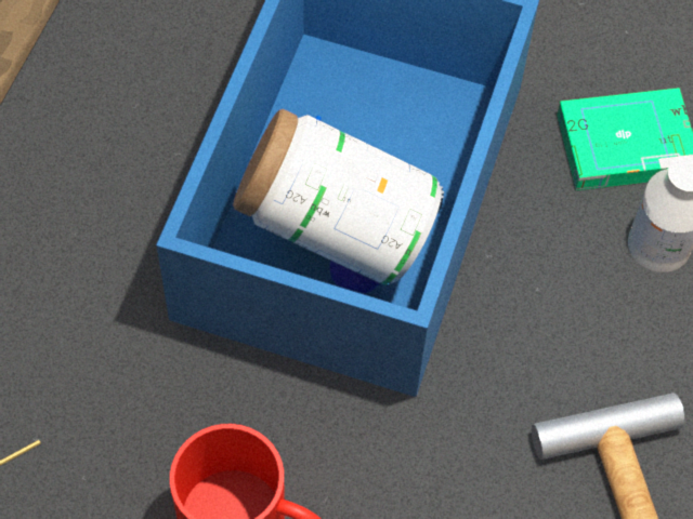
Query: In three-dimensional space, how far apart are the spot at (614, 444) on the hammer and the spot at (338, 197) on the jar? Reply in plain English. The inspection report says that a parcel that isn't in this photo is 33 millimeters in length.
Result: The straight-line distance between the spot at (614, 444) on the hammer and the spot at (338, 197) on the jar is 274 millimeters.
